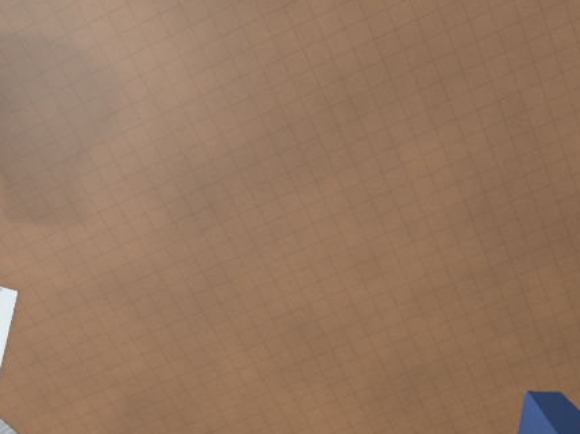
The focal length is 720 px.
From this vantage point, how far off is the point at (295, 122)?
About 334 mm.
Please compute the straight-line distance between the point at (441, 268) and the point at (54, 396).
About 216 mm.
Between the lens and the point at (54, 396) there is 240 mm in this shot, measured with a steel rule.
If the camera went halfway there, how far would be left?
That comes to 120 mm.
